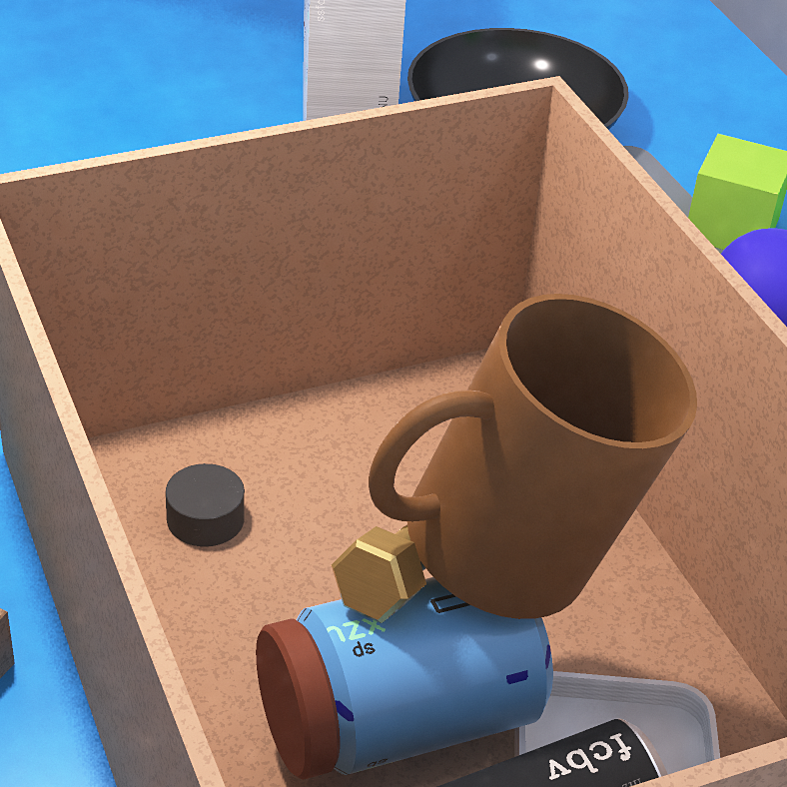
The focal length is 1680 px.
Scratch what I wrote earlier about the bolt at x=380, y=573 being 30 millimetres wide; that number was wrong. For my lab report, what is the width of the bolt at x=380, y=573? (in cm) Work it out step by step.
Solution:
Depth ≈ 67.6 cm
Edge pixels: (342, 602), (414, 545)
Span in the image = √((414 − 342)² + (602 − 545)²) = 92 px
Actual span = depth × span in the image ÷ focal length = 67.6 × 92 ÷ 1680 = 3.7 cm
